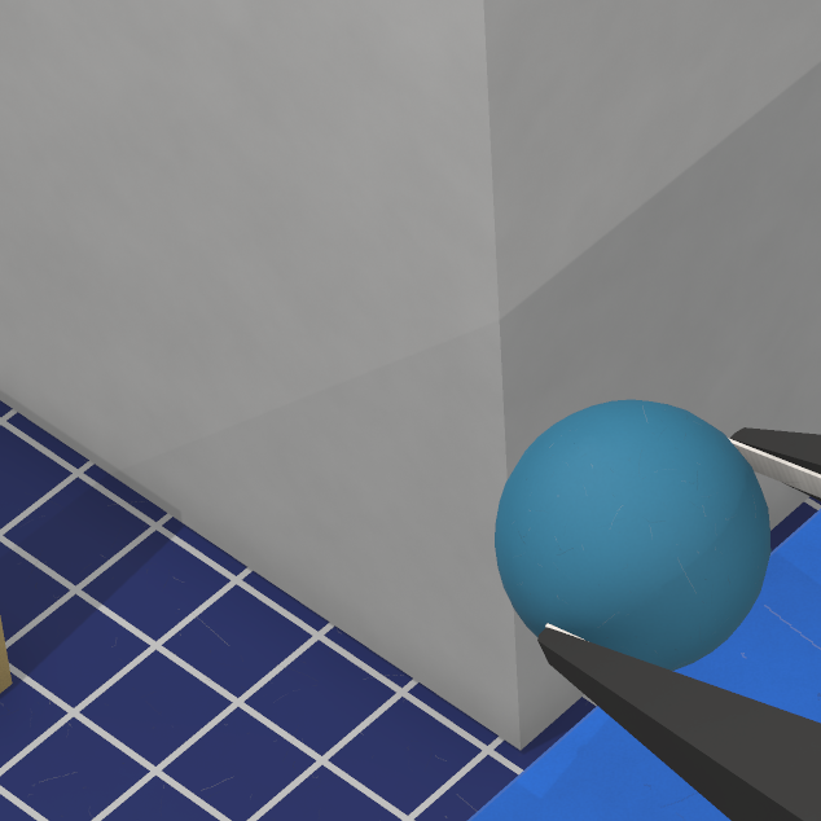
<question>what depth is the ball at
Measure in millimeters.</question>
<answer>1075</answer>
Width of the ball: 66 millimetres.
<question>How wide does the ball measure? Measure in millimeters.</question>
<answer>66</answer>
